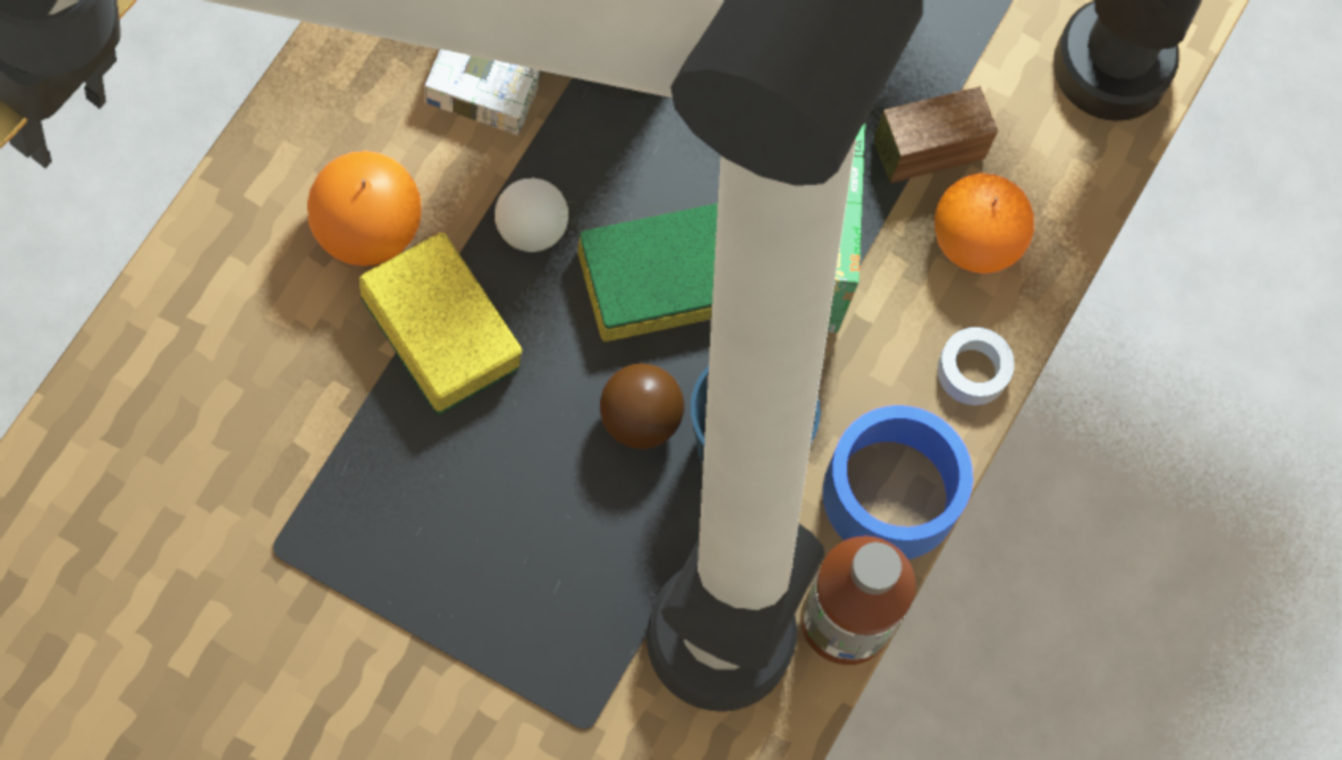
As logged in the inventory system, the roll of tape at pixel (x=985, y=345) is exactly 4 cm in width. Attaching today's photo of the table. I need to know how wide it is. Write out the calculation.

Physical span ≈ 4.0 cm (your figure)
So the width is 4.0 cm.
